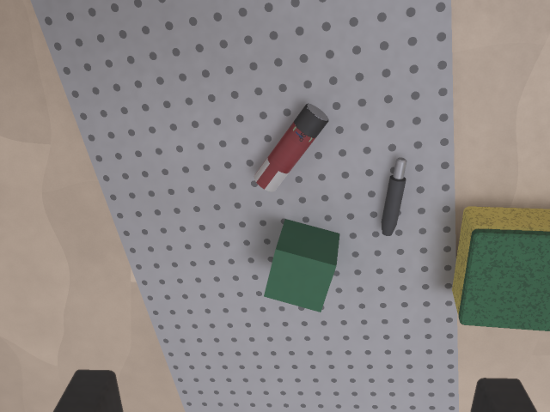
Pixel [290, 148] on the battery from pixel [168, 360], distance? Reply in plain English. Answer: The distance is about 202 mm.
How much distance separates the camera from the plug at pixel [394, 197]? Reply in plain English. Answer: The plug at pixel [394, 197] sits about 254 mm away.
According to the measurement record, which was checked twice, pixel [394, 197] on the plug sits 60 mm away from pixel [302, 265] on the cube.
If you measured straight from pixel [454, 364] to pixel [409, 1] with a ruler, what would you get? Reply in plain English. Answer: Straight line: 223 mm.
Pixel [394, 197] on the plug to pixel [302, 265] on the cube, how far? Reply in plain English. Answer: Based on your figure, 60 mm.
